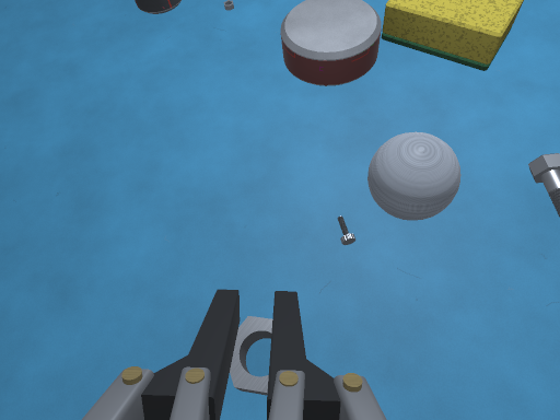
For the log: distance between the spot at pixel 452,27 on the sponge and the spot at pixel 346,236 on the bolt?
19.9 centimeters or so.

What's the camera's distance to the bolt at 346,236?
It's about 25.9 centimeters away.

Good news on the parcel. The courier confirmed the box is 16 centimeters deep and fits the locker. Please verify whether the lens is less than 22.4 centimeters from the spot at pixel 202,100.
No.

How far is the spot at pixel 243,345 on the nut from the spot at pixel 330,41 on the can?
Roughly 24.2 centimeters.

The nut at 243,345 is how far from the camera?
22.5 centimeters or so.

